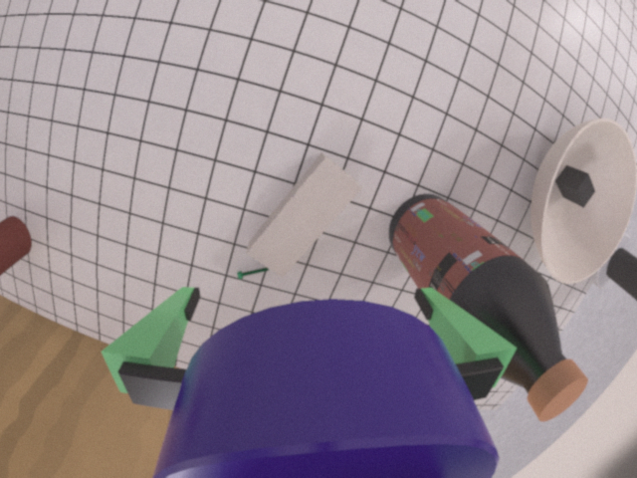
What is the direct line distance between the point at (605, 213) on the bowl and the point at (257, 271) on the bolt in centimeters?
about 40.3 cm
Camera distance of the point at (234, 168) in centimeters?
about 24.7 cm
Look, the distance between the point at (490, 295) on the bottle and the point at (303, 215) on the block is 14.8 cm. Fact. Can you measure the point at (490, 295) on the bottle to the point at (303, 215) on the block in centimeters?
14.8 cm
